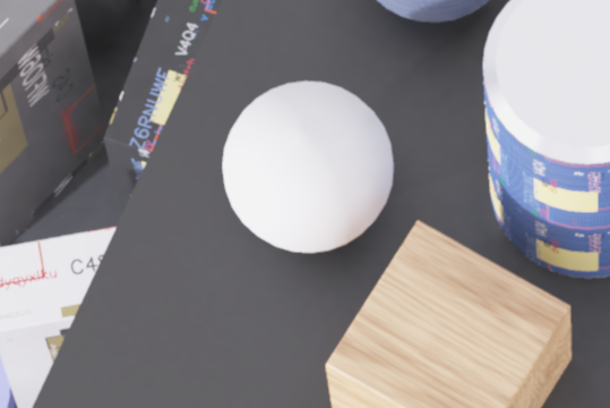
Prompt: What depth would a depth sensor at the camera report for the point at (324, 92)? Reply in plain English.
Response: Relative to the camera, the point at (324, 92) sits at a depth of 6.1 feet.

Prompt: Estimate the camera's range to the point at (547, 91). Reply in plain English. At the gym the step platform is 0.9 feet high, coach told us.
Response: The point at (547, 91) is at a depth of 5.8 feet.

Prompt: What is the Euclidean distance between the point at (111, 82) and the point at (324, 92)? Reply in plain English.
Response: The distance from the point at (111, 82) to the point at (324, 92) is 2.3 feet.

